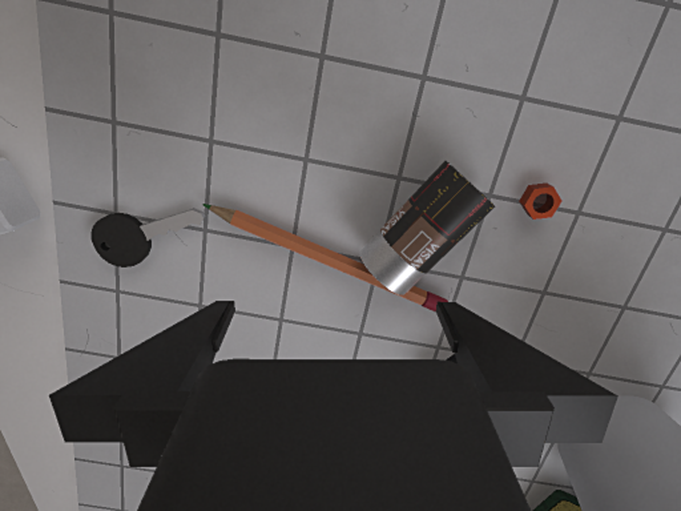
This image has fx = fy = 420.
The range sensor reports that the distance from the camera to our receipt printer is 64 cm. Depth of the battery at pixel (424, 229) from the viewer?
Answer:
15.7 cm
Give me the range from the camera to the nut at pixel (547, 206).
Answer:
17.5 cm
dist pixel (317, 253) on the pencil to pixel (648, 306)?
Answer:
15.5 cm
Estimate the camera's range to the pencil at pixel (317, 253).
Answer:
18.2 cm
